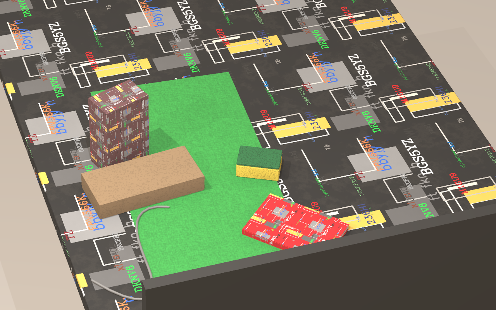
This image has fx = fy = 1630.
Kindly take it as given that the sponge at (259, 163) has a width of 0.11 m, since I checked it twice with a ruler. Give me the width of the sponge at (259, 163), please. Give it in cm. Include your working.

Physical size = 11.0 cm, as given
There's nothing to calculate: the width is 11.0 cm.
